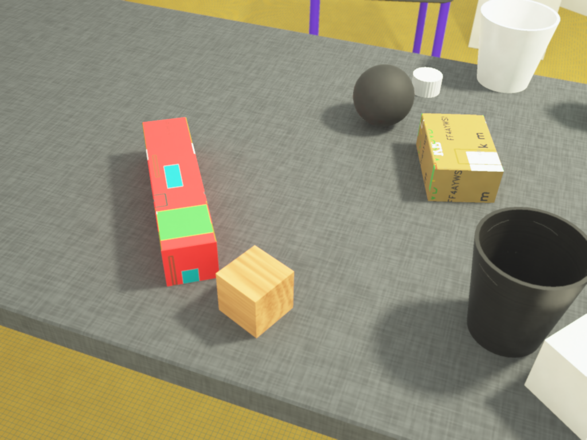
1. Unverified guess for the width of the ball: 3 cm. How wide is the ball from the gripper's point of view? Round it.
About 6 cm
